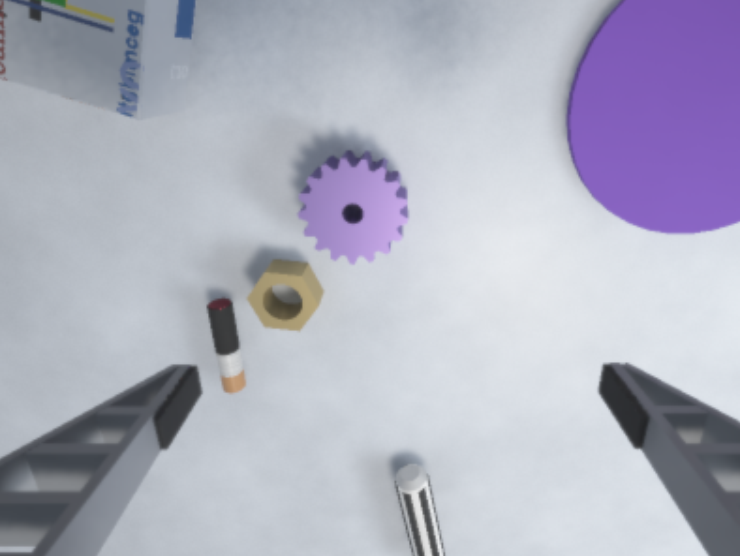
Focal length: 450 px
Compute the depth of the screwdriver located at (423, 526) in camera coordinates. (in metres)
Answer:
0.233 m
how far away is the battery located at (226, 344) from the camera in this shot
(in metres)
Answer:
0.2 m
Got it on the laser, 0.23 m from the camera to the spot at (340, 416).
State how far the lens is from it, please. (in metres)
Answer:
0.23 m
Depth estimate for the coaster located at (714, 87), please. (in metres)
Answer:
0.147 m
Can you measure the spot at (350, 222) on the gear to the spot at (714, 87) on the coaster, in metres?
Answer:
0.139 m
